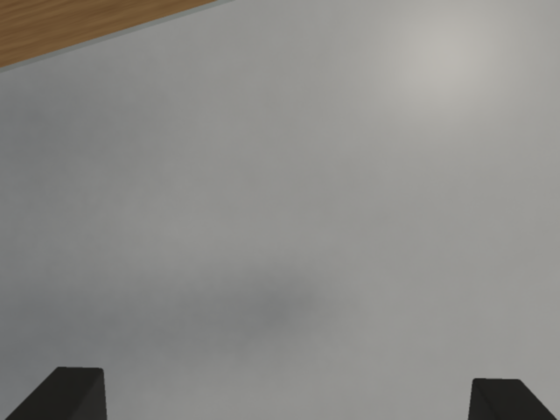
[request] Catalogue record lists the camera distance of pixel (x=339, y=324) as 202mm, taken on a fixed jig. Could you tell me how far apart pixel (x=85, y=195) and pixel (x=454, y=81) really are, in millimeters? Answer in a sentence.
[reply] In the real scene, pixel (x=85, y=195) and pixel (x=454, y=81) are separated by 139mm, point to point.
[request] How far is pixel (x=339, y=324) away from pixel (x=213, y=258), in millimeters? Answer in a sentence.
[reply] The direct distance between pixel (x=339, y=324) and pixel (x=213, y=258) works out to 55mm.
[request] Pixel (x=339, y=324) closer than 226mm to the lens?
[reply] Yes.
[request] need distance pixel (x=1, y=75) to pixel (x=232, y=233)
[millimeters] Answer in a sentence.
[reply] Measured in 3D, the distance from pixel (x=1, y=75) to pixel (x=232, y=233) is 97mm.
